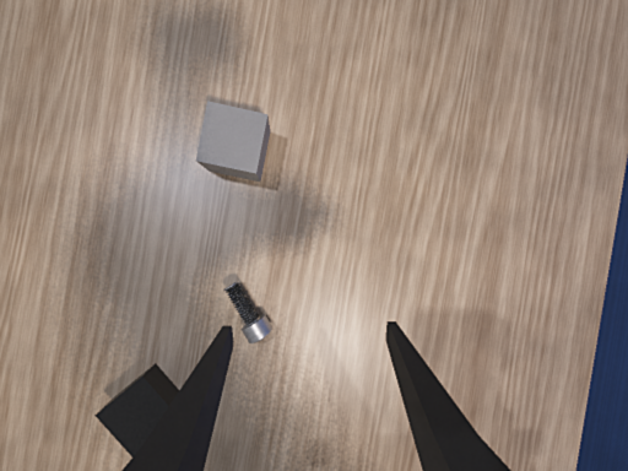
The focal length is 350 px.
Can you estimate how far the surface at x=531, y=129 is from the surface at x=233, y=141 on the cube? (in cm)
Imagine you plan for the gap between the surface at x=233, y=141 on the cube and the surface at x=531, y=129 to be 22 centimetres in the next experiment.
About 21.8 centimetres.
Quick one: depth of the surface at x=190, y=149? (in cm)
About 24 centimetres from the camera.
